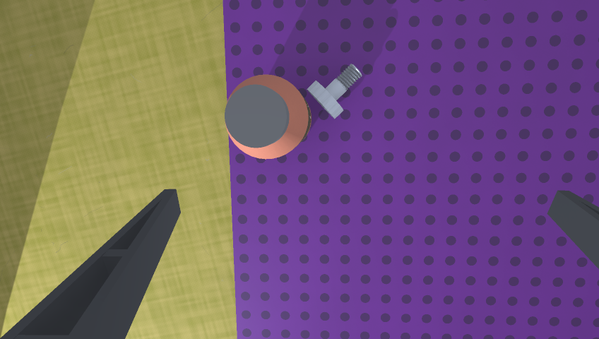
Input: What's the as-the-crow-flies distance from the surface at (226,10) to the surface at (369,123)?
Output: approximately 135 millimeters
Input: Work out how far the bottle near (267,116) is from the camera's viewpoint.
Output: approximately 165 millimeters
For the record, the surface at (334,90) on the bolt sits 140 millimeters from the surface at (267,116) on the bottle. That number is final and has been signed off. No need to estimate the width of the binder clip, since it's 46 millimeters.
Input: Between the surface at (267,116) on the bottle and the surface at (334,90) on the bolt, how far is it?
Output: 140 millimeters
